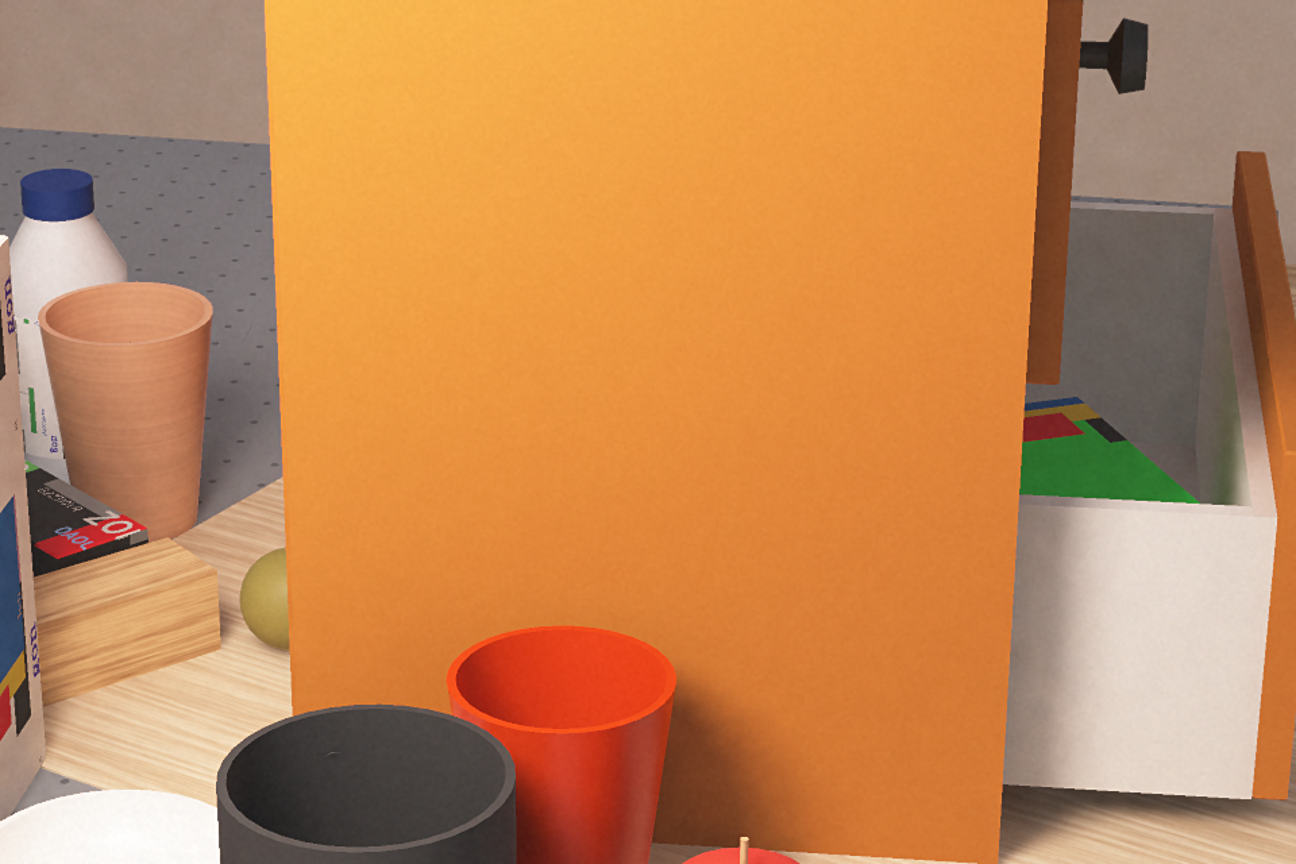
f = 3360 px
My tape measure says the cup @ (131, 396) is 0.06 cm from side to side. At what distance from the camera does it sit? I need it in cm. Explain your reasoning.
0.06 cm can't be right, so I'll go by the picture.
Real span ≈ 6.0 cm
Edges: (55, 405), (204, 416)
Apparent span = √((204 - 55)² + (416 - 405)²) = 149 px
Distance from the camera = focal length × real span / apparent span = 3360 × 6.0 / 149 = 135.3 cm
